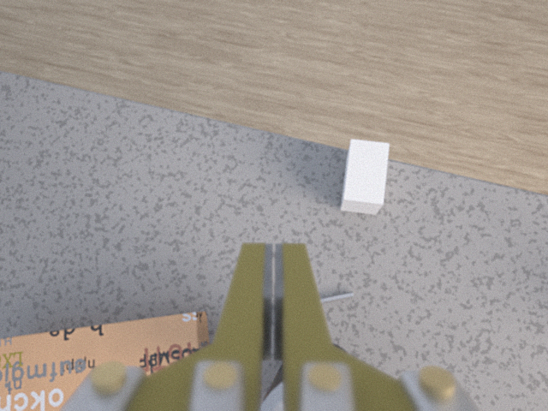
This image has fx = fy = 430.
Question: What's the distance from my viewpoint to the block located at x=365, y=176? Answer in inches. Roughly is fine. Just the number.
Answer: 10

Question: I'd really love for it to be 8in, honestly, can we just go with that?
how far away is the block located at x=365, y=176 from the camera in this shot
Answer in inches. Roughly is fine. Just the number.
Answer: 10

